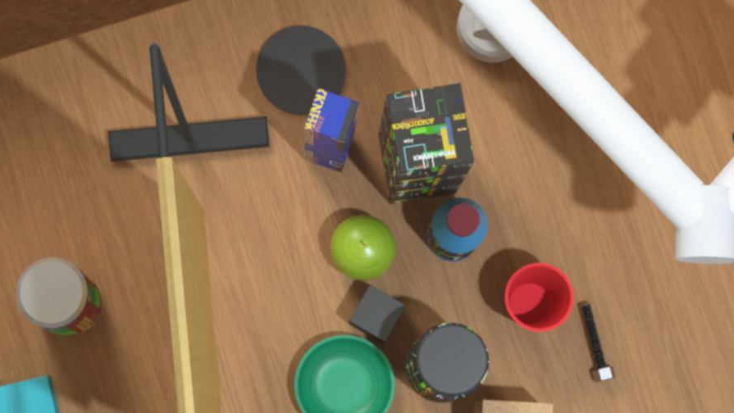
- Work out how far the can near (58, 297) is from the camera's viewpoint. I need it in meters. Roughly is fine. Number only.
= 1.6
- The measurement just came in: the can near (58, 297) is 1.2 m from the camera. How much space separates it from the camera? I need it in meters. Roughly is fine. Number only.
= 1.2
